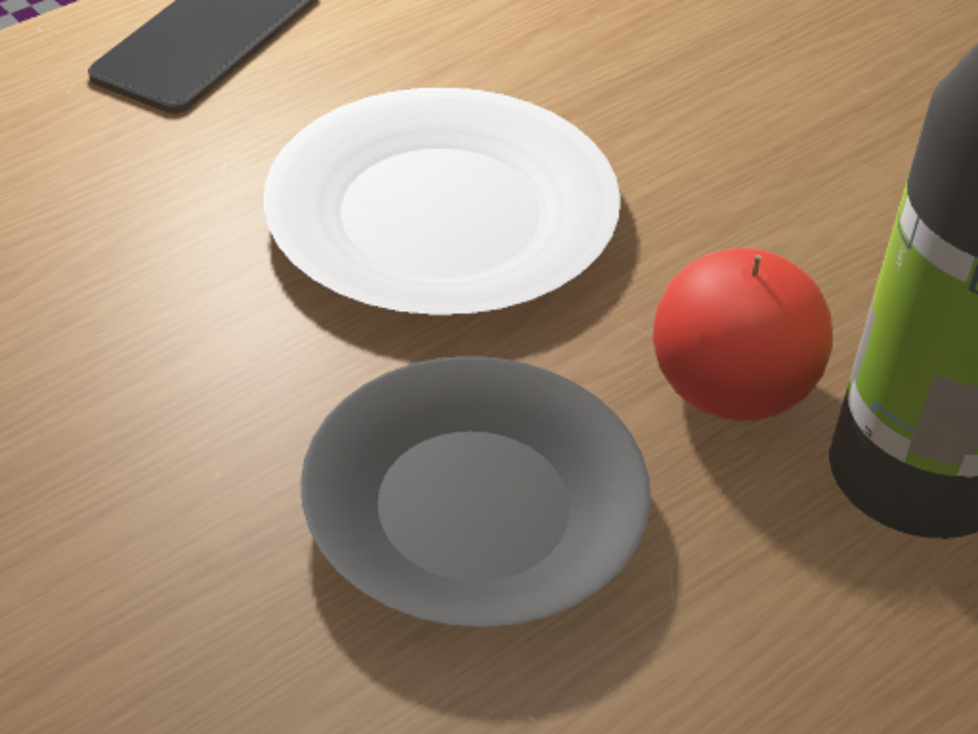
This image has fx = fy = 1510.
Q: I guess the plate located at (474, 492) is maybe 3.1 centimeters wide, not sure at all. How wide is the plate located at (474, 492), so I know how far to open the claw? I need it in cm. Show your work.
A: Distance ≈ 62.7 cm
Edges: (302, 491), (648, 491)
Size in the image = 648 - 302 = 346 px
Actual size = distance · size in the image / focal length = 62.7 · 346 / 1510 = 14.4 cm
